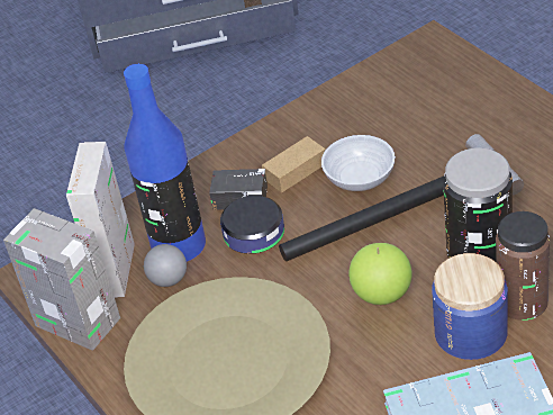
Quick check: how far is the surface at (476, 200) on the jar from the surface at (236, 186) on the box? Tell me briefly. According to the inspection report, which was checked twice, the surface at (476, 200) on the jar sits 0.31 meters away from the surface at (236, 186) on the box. Straight line: 0.31 meters.
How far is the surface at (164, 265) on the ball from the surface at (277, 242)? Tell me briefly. I get 0.14 meters.
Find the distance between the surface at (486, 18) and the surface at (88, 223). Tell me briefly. Straight line: 1.51 meters.
